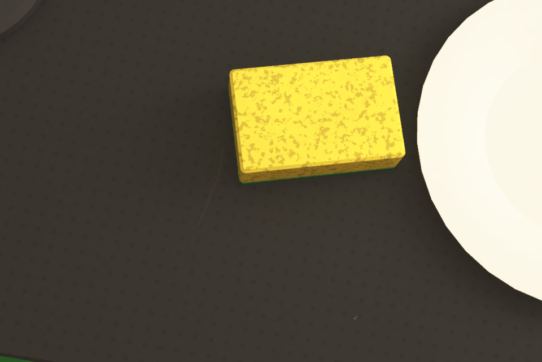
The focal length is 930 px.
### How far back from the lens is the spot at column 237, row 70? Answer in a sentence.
The spot at column 237, row 70 sits 62.2 cm from the camera.

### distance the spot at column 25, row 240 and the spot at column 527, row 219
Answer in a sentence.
Between the spot at column 25, row 240 and the spot at column 527, row 219, the distance is 34.4 cm.

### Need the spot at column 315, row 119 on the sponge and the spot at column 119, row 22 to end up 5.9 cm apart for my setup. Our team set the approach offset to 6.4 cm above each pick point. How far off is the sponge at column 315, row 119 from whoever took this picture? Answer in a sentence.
The camera is separated from the sponge at column 315, row 119 by 61.7 cm.

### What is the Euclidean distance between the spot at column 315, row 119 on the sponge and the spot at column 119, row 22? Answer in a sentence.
As the crow flies, the spot at column 315, row 119 on the sponge to the spot at column 119, row 22 is 16.2 cm.

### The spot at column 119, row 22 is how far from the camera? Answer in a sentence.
The spot at column 119, row 22 has a depth from the camera of 66.3 cm.

